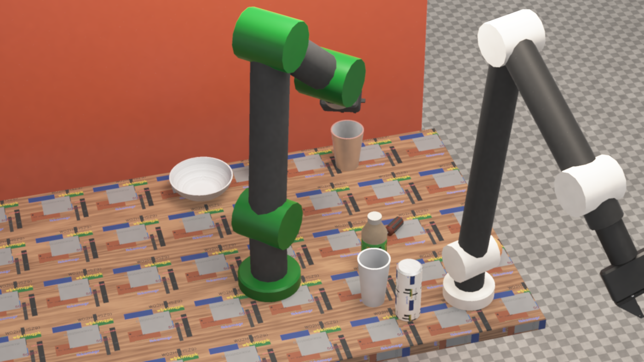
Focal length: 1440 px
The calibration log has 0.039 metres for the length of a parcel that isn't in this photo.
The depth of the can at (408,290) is 2.9 metres.
